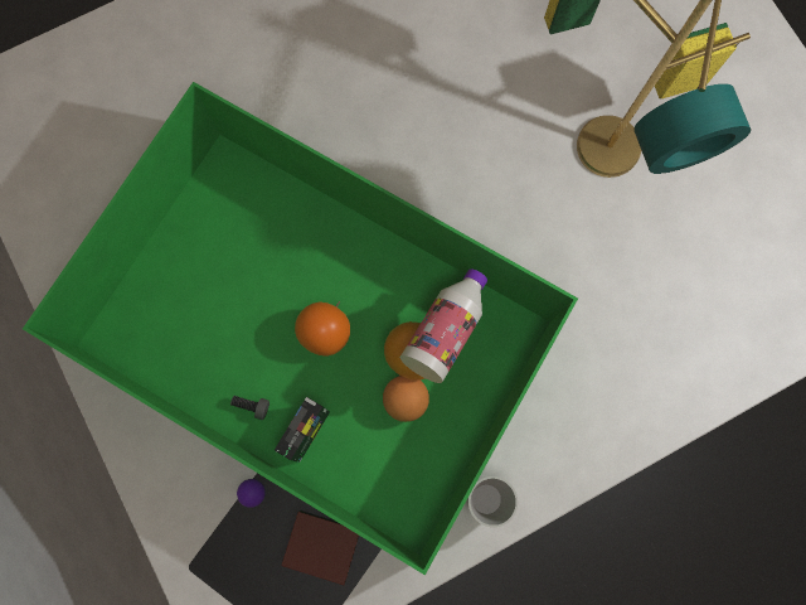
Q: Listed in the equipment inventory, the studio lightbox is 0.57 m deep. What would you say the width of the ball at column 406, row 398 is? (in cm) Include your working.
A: Distance ≈ 113.9 cm
Edge pixels: (383, 394), (427, 405)
Apparent span = √((427 − 383)² + (405 − 394)²) = 45 px
Focal length ≈ 810 px
Actual span = distance × apparent span / focal length = 113.9 × 45 / 810 = 6.3 cm
